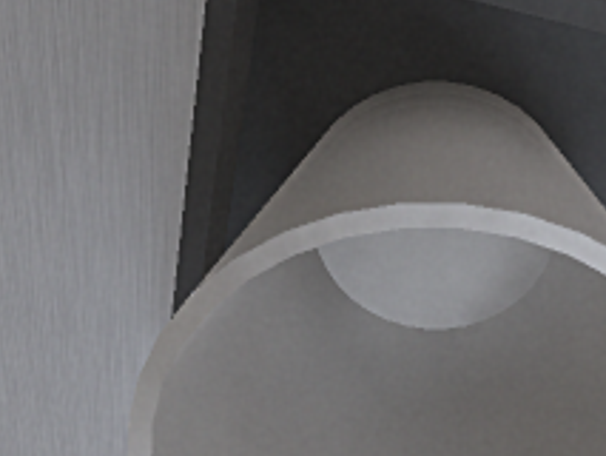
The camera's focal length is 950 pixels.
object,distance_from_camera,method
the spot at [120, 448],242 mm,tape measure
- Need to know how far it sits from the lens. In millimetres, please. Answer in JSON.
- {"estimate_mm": 242}
